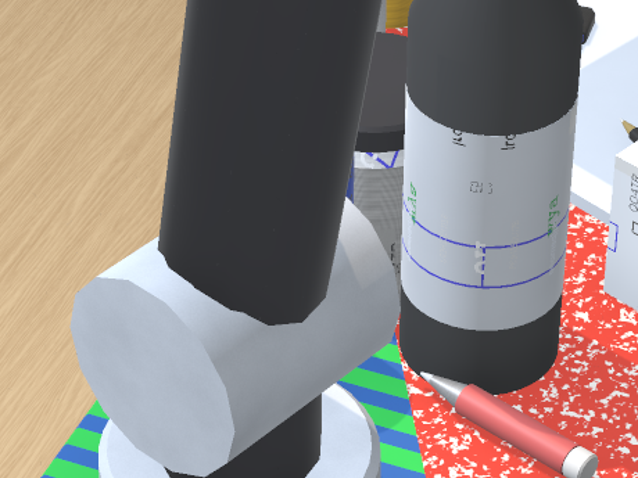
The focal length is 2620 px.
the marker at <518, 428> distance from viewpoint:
1.18 m
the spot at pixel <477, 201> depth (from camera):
1.15 m
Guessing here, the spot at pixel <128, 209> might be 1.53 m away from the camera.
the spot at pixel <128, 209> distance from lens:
2.8 m
